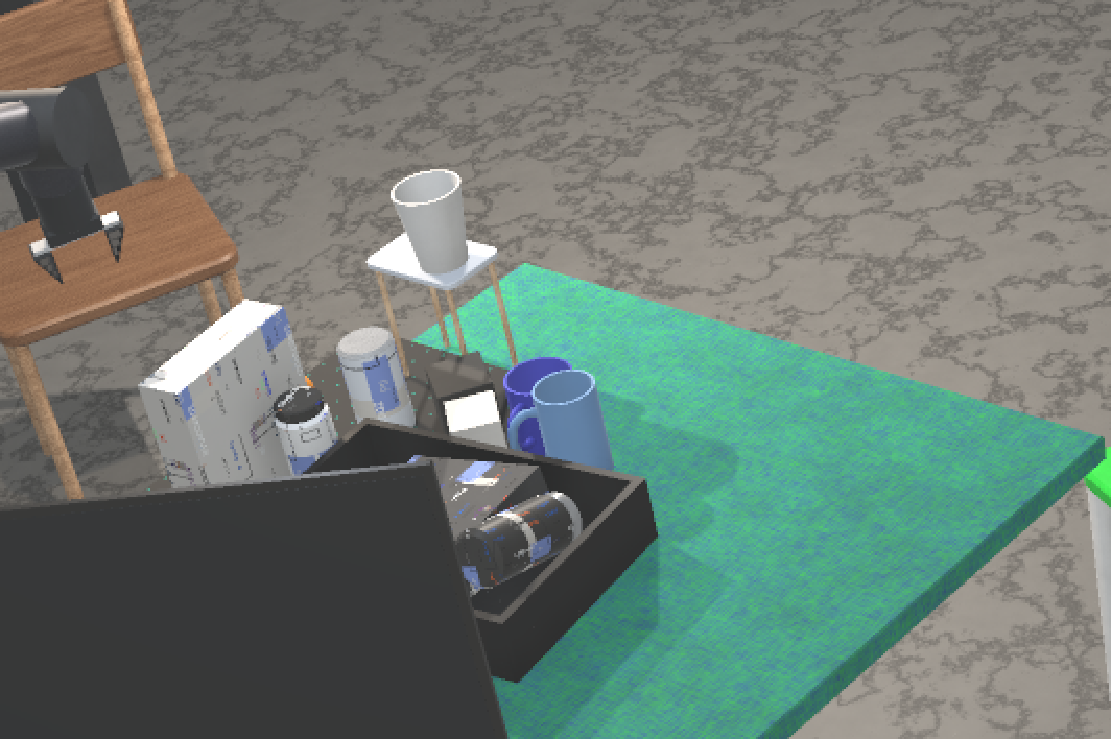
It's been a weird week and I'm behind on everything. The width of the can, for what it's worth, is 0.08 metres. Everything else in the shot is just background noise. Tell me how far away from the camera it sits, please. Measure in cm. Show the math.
Real size = 8.0 cm (from the question)
Endpoints: (349, 388), (401, 373)
Size in the image = √((401 − 349)² + (388 − 373)²) = 54 px
Focal length ≈ 2640 px
Depth = focal length × real size ÷ size in the image = 2640 × 8.0 ÷ 54 = 391.1 cm
